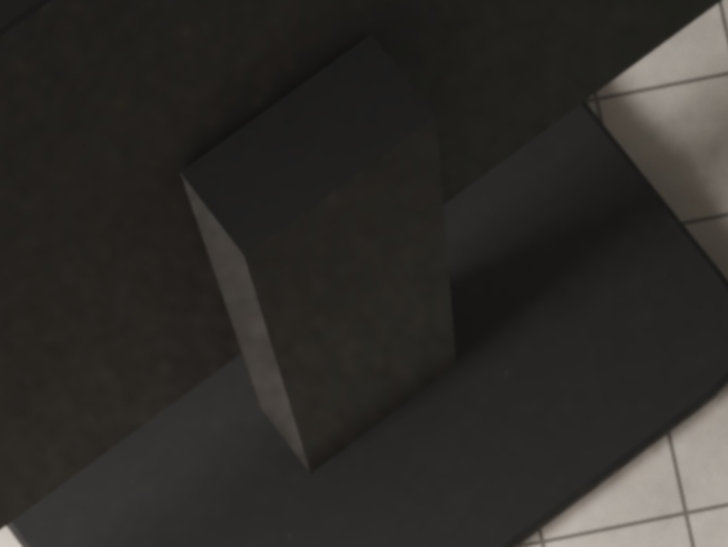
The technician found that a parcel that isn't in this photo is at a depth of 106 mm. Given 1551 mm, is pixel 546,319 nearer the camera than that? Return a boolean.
true
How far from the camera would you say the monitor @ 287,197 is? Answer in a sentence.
The depth is 832 mm.
